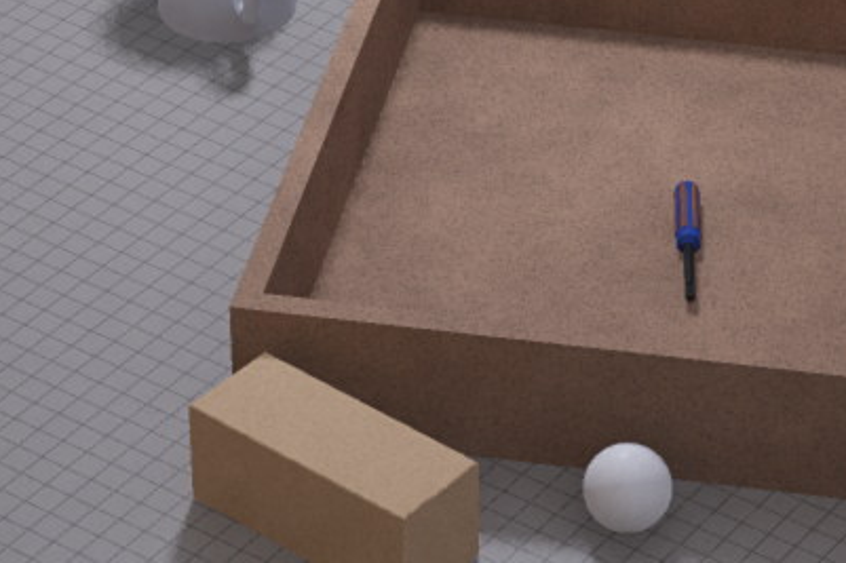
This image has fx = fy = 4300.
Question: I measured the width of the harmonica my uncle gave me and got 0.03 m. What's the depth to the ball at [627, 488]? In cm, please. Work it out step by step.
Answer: Real span ≈ 4.1 cm
Opposite edges: (584, 477), (668, 498)
Span in the image = √((668 − 584)² + (498 − 477)²) = 87 px
Depth = focal length × real span / span in the image = 4300 × 4.1 / 87 = 202.6 cm
